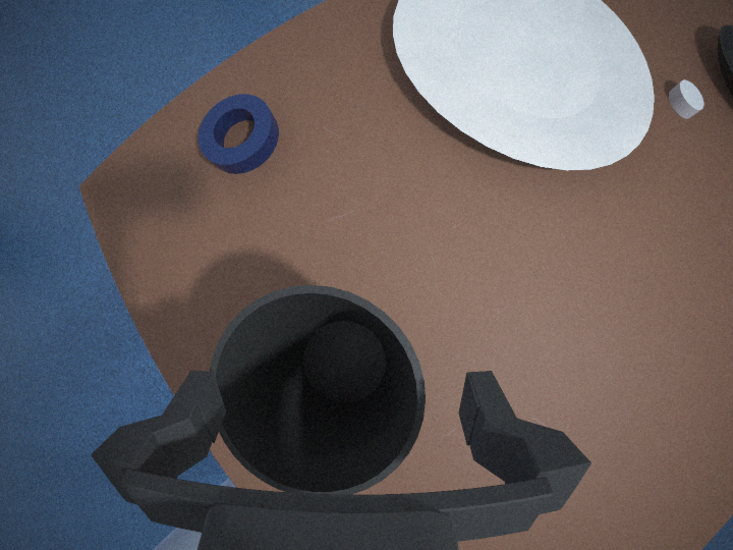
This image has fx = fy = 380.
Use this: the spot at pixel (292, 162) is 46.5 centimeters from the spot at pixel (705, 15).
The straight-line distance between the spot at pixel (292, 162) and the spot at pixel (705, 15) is 46.5 centimeters.
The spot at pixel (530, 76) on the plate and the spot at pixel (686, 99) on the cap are 13.7 centimeters apart.
